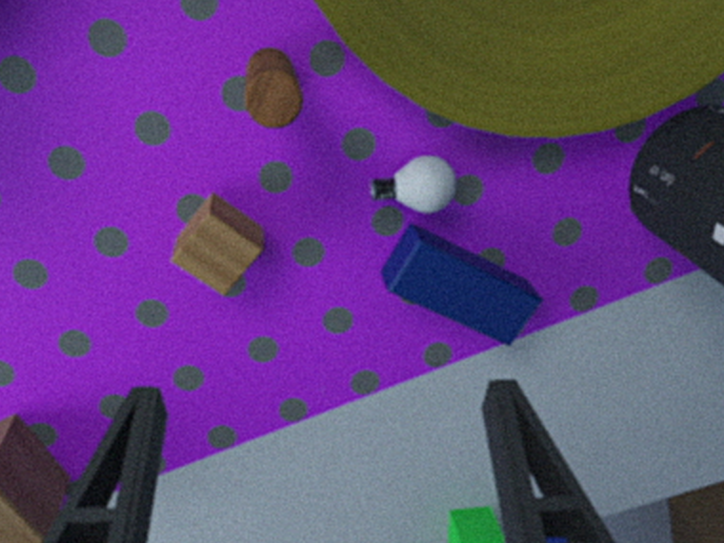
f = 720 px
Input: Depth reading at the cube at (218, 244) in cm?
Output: 32.9
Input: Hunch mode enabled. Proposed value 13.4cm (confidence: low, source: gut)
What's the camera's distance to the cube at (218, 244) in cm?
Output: 32.9
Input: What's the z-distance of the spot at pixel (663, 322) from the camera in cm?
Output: 42.3
